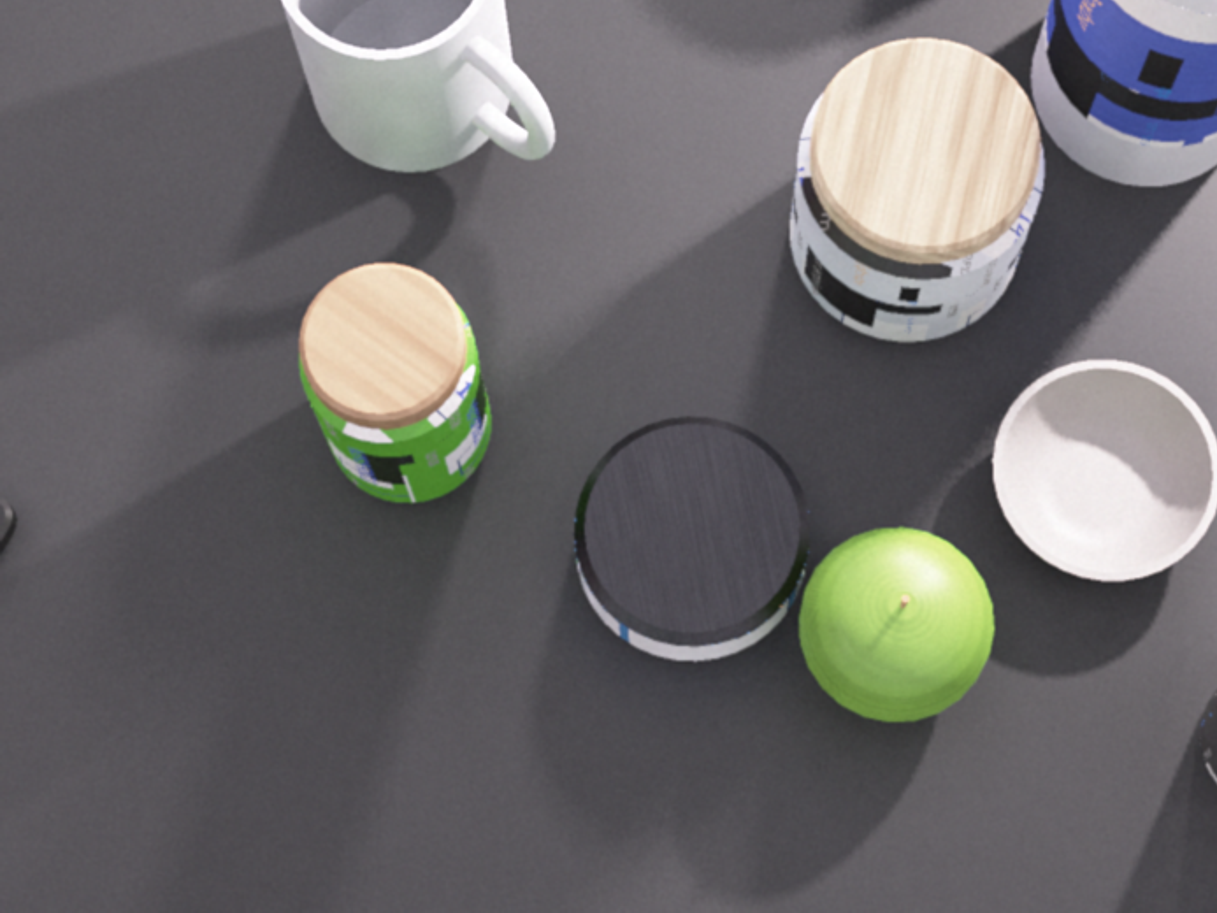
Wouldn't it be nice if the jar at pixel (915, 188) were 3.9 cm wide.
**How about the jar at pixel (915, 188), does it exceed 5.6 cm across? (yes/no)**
yes

